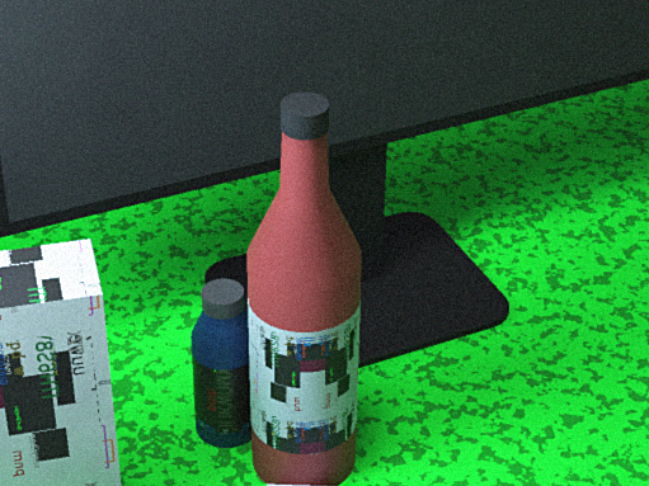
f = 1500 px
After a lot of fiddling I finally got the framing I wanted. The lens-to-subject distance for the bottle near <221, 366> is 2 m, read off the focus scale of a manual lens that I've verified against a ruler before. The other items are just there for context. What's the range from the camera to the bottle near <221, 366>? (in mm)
2000
